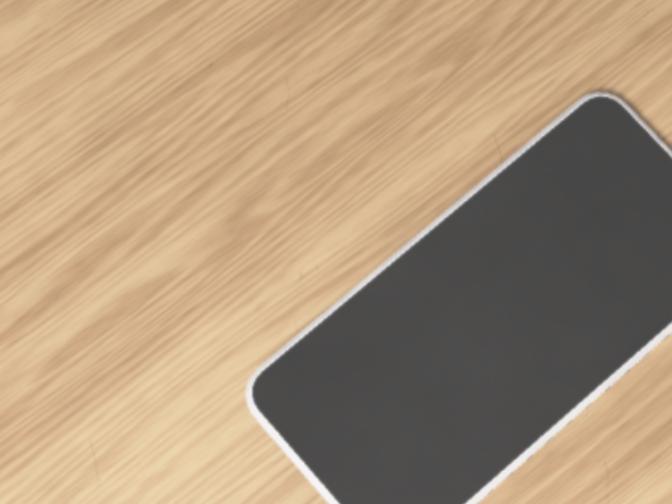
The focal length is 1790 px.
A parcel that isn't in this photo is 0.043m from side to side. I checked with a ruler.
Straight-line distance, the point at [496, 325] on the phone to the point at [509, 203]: 0.04m.
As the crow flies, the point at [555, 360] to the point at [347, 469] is 0.07m.
